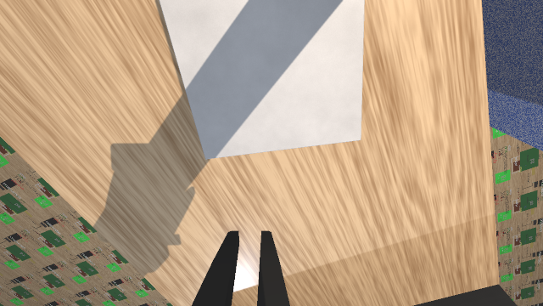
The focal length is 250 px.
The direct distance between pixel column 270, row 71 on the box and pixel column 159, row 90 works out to 13 cm.
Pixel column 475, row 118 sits 29 cm from the camera.
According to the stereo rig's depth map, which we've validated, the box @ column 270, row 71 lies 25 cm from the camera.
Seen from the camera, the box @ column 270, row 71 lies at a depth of 25 cm.
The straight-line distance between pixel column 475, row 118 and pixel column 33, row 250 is 229 cm.
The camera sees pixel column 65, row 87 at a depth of 28 cm.
